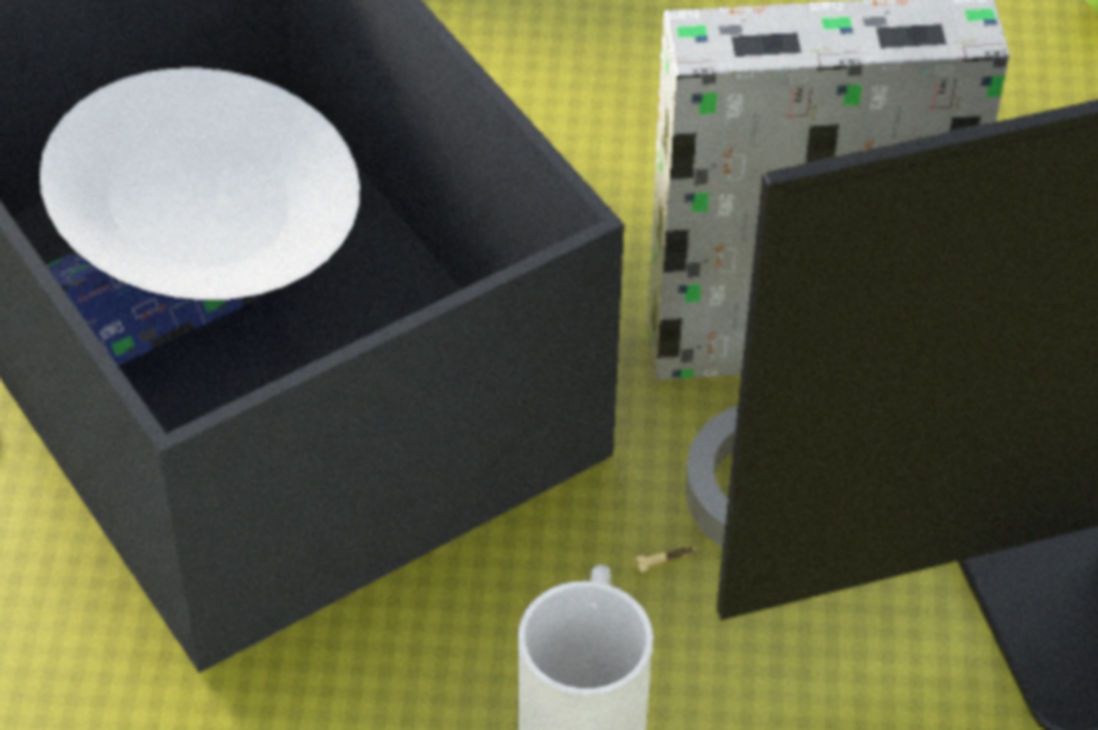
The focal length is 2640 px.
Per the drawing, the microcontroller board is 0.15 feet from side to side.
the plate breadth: 0.6 feet
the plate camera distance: 5.4 feet
